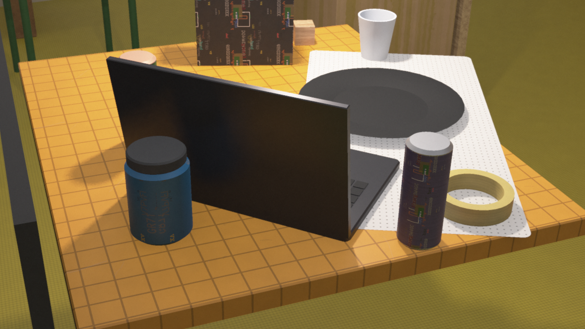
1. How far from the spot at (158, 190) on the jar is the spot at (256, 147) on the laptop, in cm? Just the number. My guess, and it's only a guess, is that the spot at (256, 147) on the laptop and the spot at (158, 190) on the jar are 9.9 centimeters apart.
12.1
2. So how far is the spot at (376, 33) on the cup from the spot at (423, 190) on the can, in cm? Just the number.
58.2
